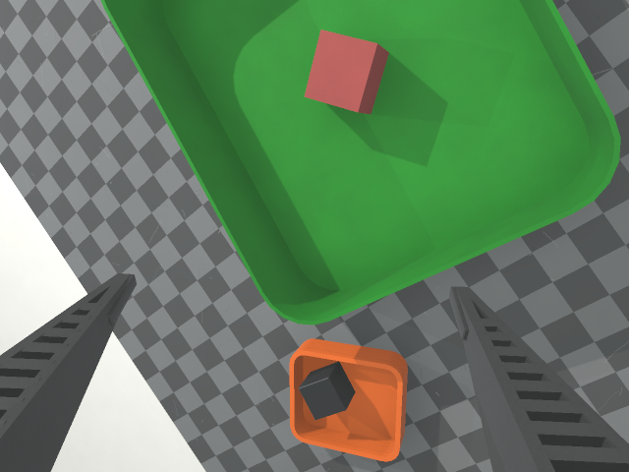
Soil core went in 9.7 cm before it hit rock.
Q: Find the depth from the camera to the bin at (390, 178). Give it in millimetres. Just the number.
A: 347
